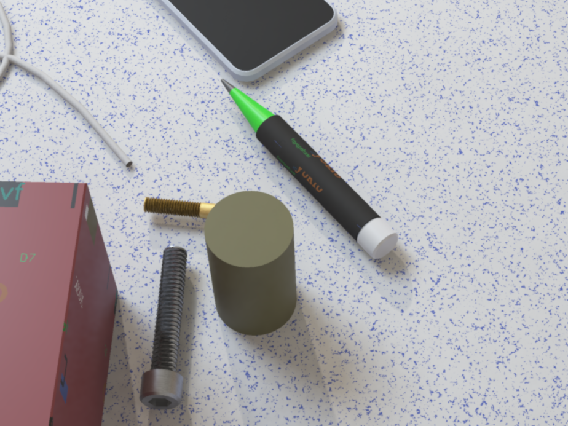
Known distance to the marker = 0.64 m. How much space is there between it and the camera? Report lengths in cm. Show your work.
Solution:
Depth = 64.0 cm (as stated)
There's nothing to calculate: the depth is 64.0 cm.
